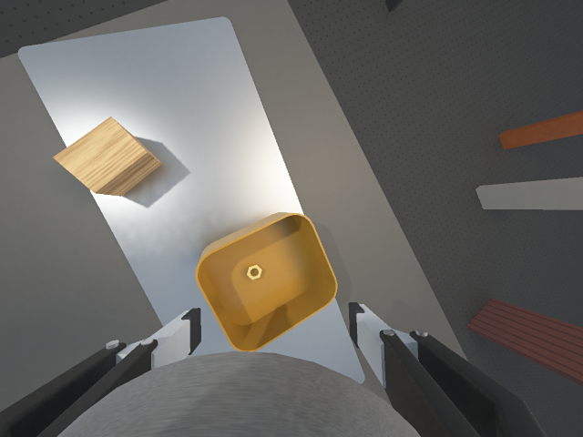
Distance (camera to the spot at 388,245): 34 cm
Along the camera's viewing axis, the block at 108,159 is 18.1 cm out.
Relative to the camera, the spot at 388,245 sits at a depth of 34 cm.
